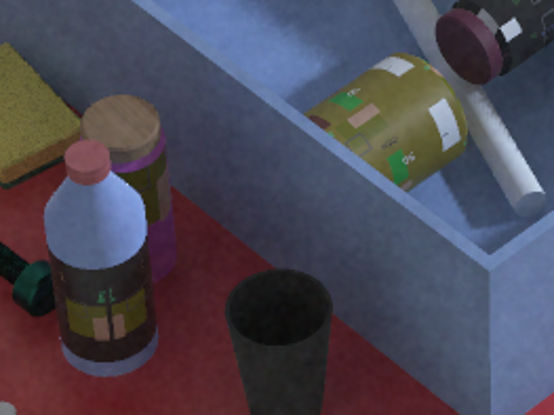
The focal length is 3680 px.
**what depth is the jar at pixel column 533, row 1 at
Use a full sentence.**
Measured from the camera, the jar at pixel column 533, row 1 is 2.66 m away.

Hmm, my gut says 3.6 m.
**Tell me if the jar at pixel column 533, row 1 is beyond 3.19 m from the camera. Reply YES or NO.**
NO

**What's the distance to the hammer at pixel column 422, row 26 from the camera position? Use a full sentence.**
The camera sees the hammer at pixel column 422, row 26 at a depth of 2.76 m.

